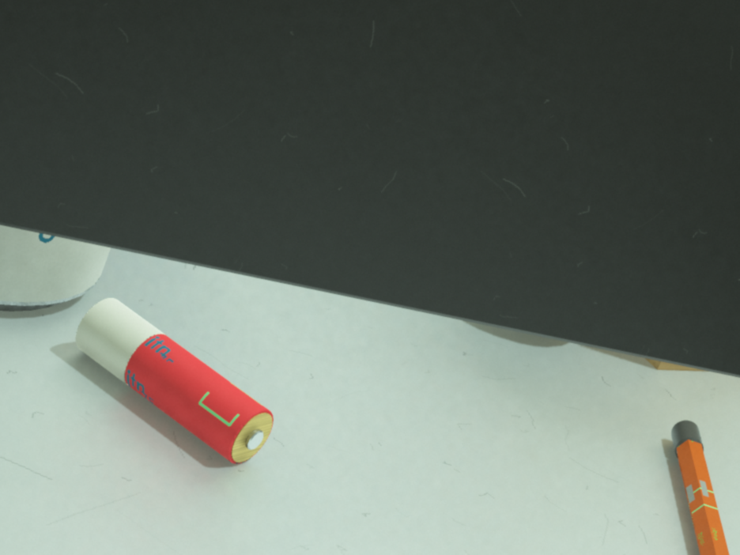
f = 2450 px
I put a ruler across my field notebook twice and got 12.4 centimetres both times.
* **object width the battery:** 1.4 centimetres
